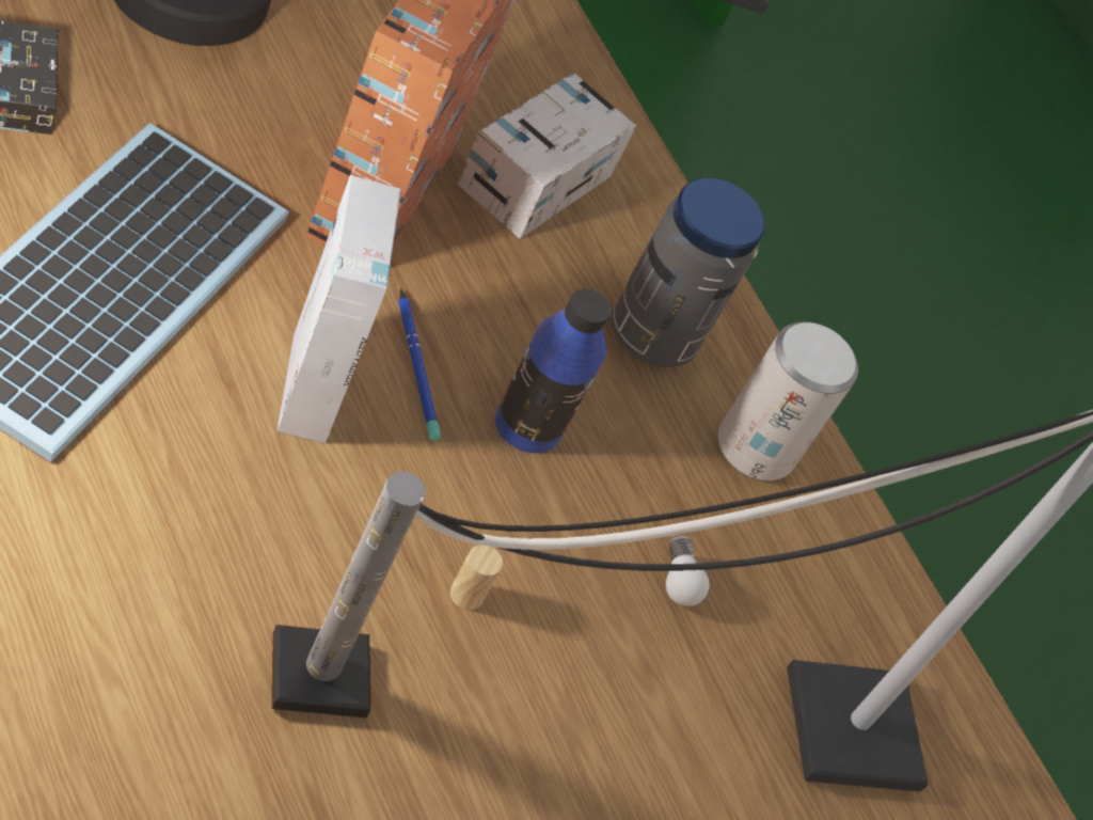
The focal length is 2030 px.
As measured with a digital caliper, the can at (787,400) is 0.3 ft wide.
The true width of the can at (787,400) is 0.3 ft.
